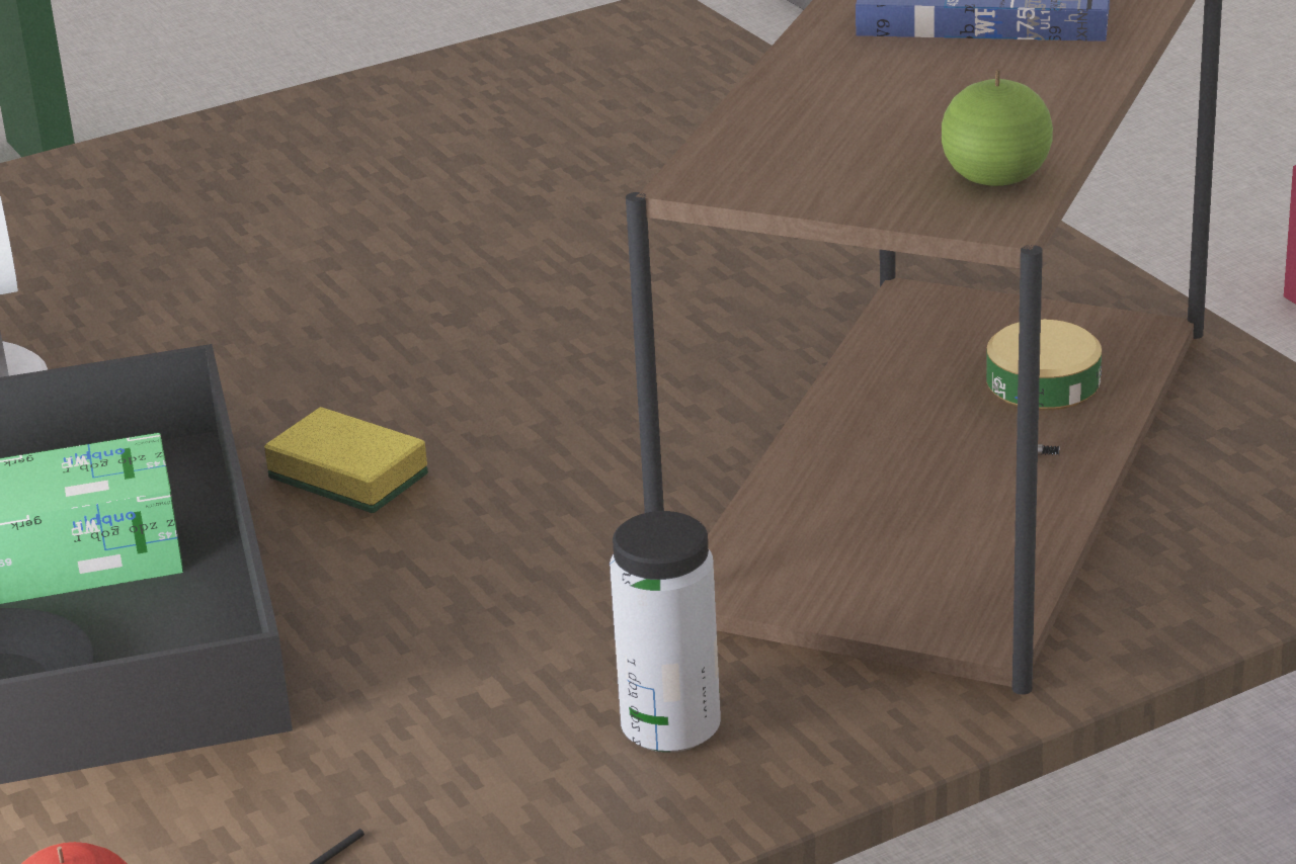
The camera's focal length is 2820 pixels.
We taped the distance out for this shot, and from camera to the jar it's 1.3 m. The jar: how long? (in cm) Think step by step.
Distance ≈ 130.0 cm (given)
Opposite edges: (659, 511), (670, 751)
Span in pixels = sqrt((670 - 659)^2 + (751 - 511)^2) = 240 px
Physical span = distance * span in pixels / focal length = 130.0 * 240 / 2820 = 11.1 cm
